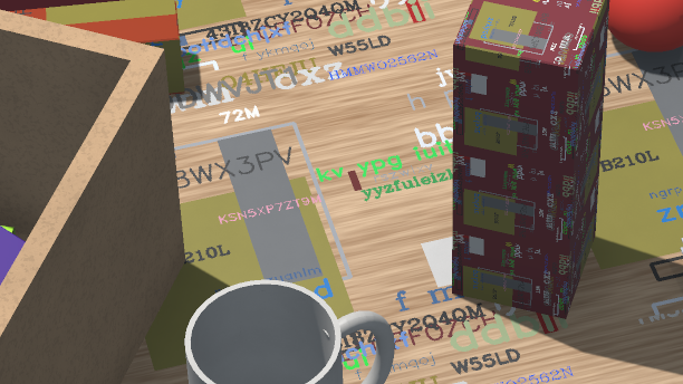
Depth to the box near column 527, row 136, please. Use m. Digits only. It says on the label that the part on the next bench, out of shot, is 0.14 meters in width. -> 1.49
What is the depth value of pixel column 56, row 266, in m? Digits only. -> 1.42
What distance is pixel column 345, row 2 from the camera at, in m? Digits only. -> 1.77
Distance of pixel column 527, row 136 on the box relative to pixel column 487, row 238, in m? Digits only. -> 0.09
